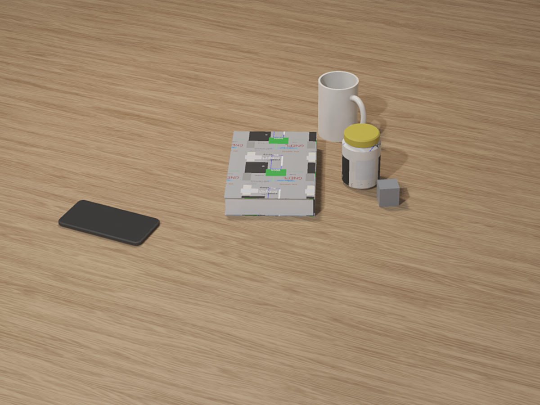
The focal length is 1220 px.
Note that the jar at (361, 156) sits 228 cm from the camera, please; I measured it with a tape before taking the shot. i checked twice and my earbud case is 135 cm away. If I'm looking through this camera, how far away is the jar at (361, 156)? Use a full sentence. The camera is separated from the jar at (361, 156) by 228 cm.
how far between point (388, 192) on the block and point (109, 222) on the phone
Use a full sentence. The distance from point (388, 192) on the block to point (109, 222) on the phone is 51 cm.
